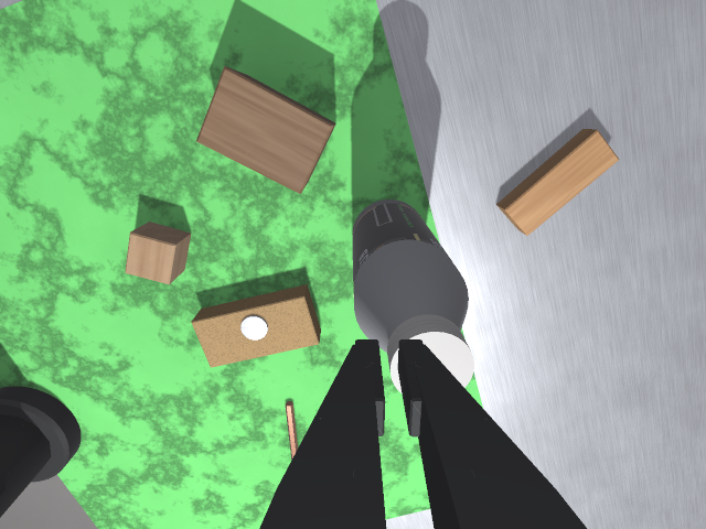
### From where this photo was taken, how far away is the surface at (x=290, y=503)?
63 mm

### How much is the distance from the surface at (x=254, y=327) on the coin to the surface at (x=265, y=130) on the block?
146 mm

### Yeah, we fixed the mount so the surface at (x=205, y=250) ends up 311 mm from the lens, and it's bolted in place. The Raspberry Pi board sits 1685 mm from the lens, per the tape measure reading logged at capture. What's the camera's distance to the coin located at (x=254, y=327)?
305 mm

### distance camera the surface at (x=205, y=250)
311 mm

